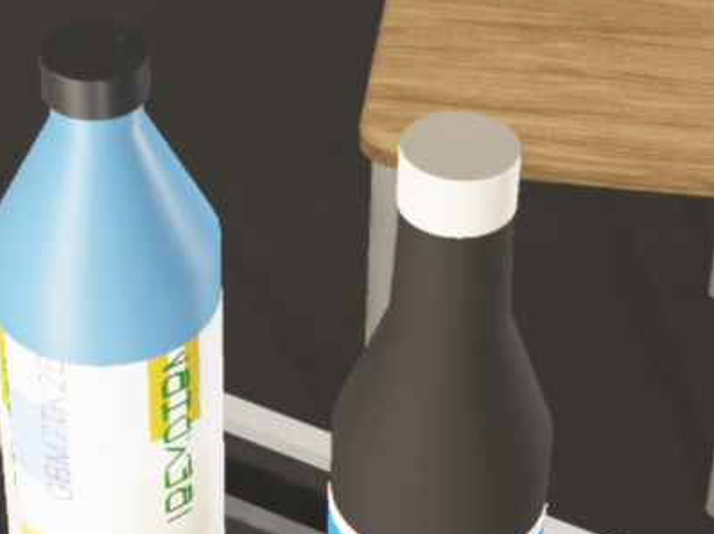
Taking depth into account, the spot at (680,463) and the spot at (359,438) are 213 centimetres apart.
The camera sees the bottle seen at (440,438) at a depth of 63 centimetres.
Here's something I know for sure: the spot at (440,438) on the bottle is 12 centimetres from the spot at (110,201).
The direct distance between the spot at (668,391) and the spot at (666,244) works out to 28 centimetres.
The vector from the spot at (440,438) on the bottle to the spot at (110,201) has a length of 12 centimetres.
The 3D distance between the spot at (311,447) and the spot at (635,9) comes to 119 centimetres.
